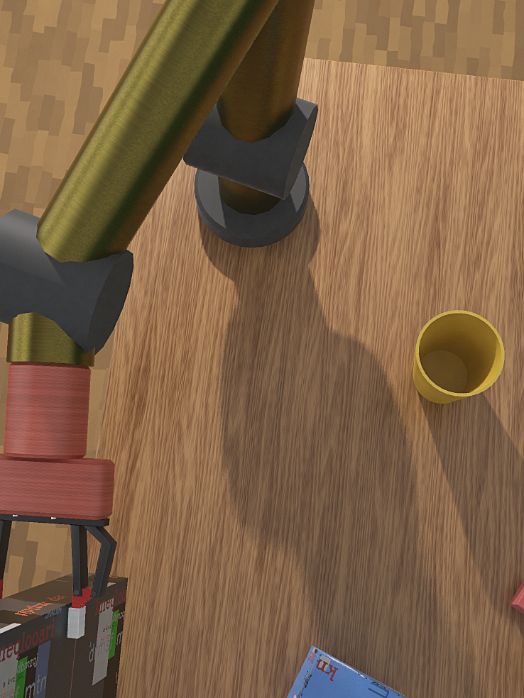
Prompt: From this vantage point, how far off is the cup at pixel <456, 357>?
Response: 1.083 m from the camera.

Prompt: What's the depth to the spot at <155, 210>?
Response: The spot at <155, 210> sits about 1.126 m away.

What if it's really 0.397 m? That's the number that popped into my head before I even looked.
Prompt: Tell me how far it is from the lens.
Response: Depth: 1.126 m.

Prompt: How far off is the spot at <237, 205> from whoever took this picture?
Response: The camera is 1.07 m from the spot at <237, 205>.

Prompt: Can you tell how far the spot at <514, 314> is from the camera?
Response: Somewhere near 1.099 m.

